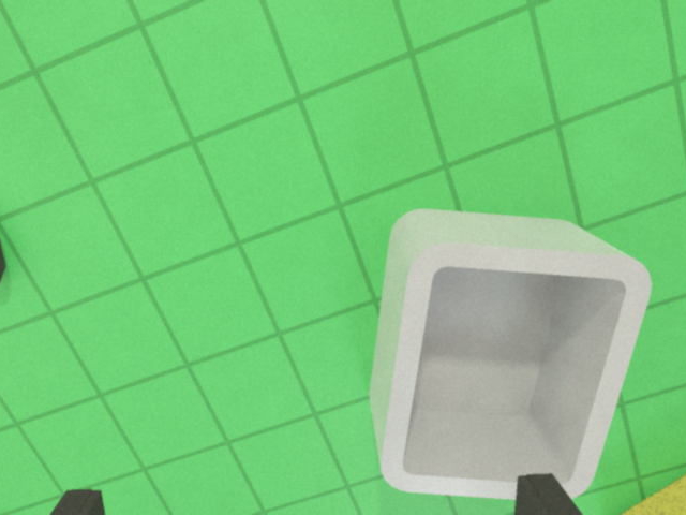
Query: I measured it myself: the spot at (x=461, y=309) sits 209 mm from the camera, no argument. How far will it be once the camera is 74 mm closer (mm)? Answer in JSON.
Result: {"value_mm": 135}
